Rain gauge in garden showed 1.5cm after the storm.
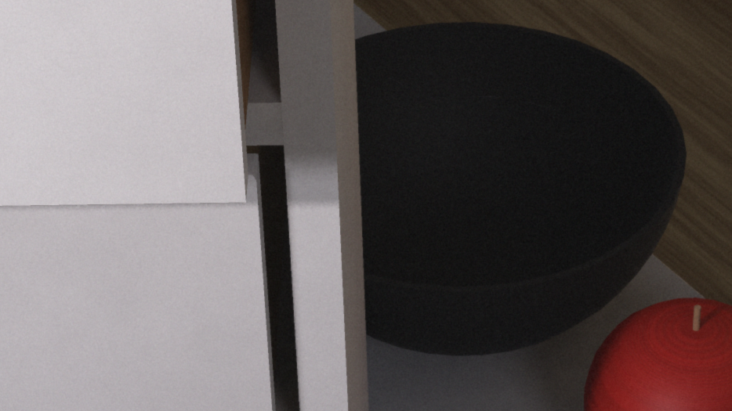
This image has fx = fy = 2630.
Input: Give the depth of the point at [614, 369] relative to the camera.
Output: about 94.8cm
